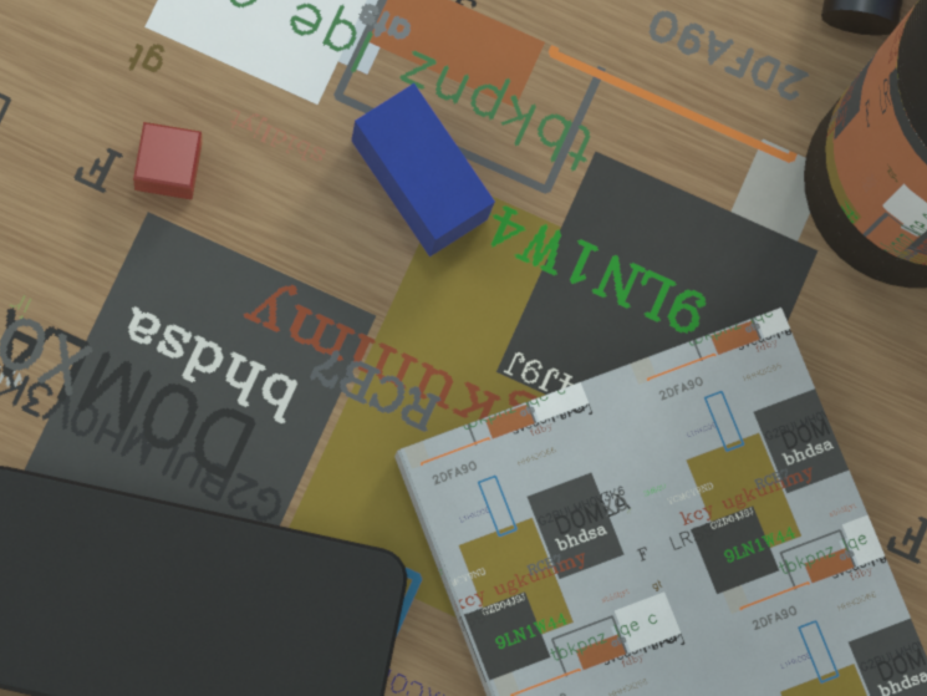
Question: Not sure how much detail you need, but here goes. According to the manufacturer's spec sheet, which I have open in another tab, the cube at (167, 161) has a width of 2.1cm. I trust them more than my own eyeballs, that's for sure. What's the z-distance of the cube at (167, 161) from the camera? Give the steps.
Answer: Actual size ≈ 2.1 cm (from the question)
Endpoints: (137, 155), (197, 165)
Size in pixels = √((197 − 137)² + (165 − 155)²) = 61 px
Focal length ≈ 3030 px
Distance = focal length × actual size / size in pixels = 3030 × 2.1 / 61 = 104.3 cm
